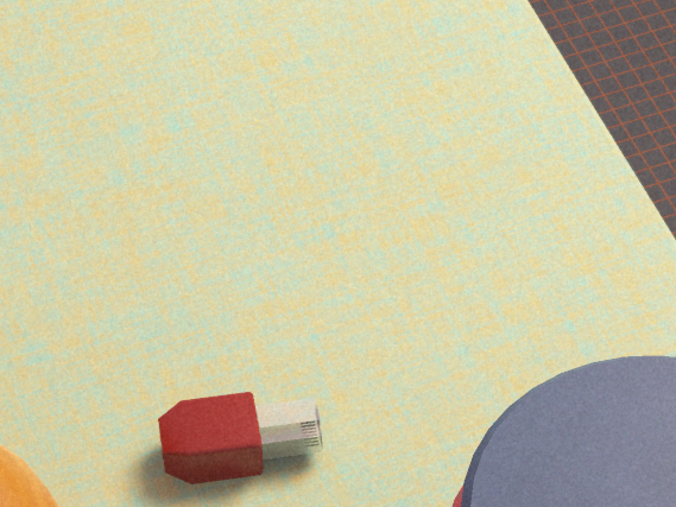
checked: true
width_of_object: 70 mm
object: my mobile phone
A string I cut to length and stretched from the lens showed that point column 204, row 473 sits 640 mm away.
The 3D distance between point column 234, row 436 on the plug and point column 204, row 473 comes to 12 mm.
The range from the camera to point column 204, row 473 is 640 mm.
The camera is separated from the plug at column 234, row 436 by 637 mm.
